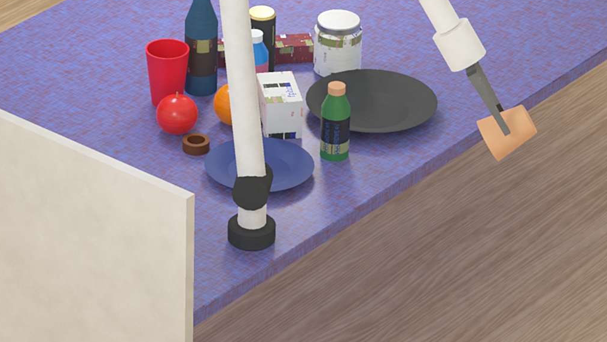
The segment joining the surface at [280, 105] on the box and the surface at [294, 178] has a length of 16 cm.
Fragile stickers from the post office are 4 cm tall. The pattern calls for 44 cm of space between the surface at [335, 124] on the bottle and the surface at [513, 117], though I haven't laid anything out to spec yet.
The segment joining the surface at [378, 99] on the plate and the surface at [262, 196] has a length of 57 cm.
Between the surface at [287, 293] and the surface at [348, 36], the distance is 74 cm.
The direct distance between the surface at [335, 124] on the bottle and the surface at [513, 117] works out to 48 cm.
